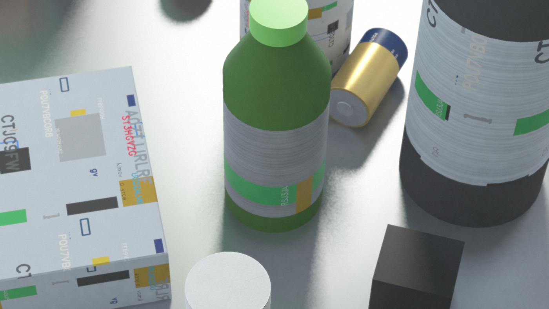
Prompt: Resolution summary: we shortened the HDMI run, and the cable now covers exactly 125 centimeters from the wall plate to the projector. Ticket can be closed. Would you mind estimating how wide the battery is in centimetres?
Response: 3.2cm.

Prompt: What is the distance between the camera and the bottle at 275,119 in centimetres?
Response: 65.8cm.

